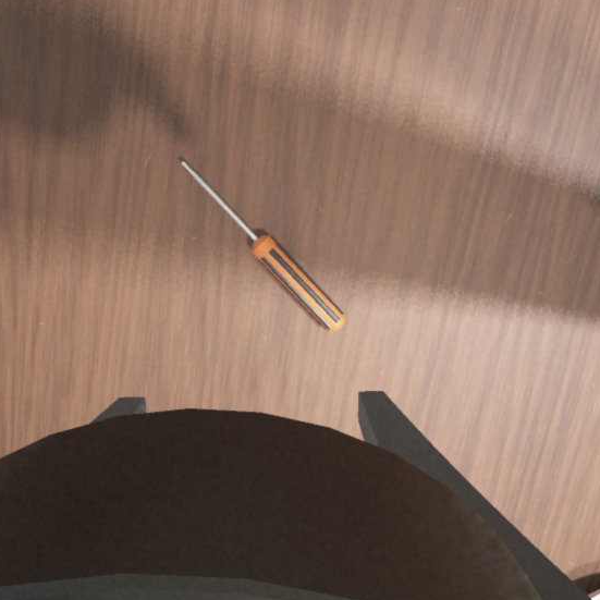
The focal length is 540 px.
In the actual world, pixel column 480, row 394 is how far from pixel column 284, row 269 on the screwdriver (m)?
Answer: Around 0.168 m
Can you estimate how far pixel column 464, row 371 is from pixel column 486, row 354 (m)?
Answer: Around 0.019 m
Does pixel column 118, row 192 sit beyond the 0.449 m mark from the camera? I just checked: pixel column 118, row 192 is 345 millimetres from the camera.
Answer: No
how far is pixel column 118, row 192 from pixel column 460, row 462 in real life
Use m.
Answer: Around 0.306 m
